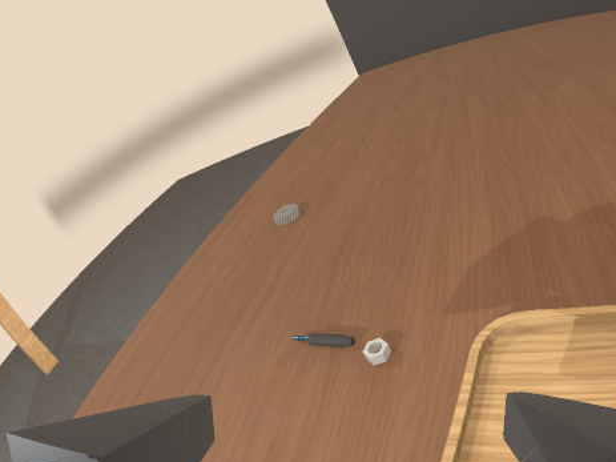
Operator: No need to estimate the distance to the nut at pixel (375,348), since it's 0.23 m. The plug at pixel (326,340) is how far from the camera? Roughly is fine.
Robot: That's 0.25 m.
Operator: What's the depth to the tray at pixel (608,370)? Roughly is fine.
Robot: 0.14 m.
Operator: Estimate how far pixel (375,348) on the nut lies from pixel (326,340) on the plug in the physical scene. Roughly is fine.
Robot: Straight line: 0.03 m.
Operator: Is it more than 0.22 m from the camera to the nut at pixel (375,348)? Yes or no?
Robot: yes
